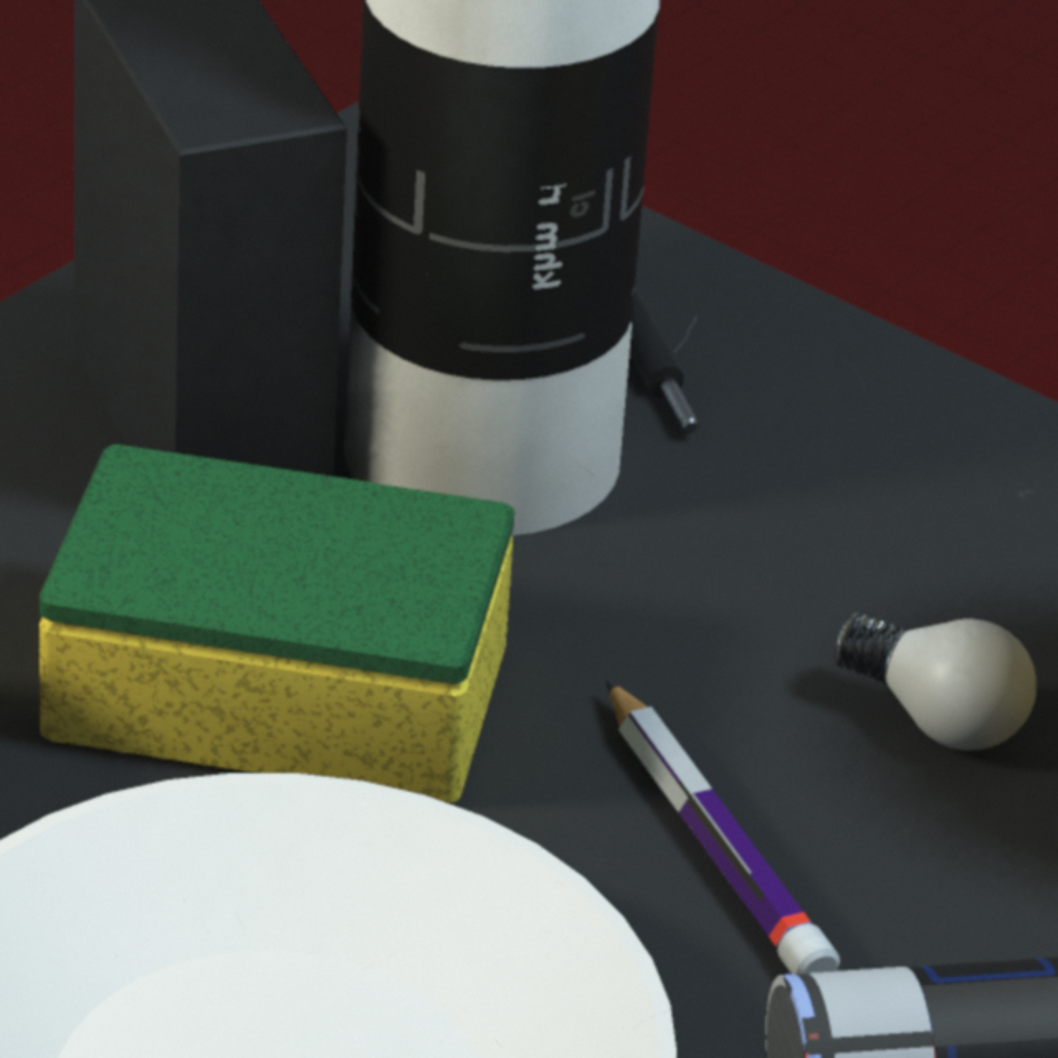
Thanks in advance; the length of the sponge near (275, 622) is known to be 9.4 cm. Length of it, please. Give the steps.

Physical span = 9.4 cm (your figure)
Answer: 9.4 cm
